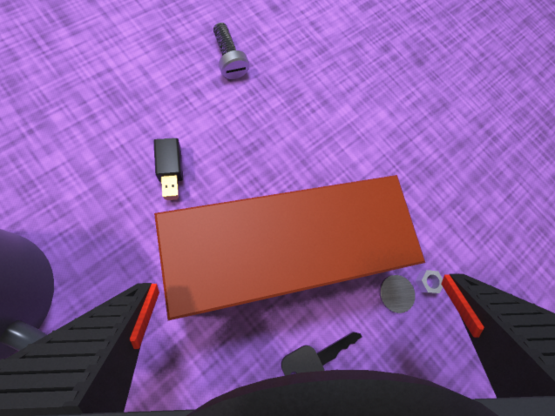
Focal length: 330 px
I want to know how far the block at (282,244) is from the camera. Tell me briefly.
Close to 138 millimetres.
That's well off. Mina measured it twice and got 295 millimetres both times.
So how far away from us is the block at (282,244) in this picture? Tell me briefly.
The depth is 295 millimetres.
